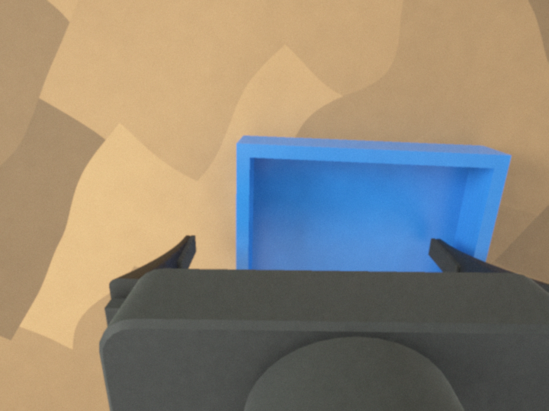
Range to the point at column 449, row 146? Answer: 15.7 centimeters
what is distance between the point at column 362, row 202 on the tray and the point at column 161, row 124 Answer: 9.8 centimeters
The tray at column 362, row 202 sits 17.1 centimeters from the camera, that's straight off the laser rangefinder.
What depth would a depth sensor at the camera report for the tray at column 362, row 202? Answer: 17.1 centimeters
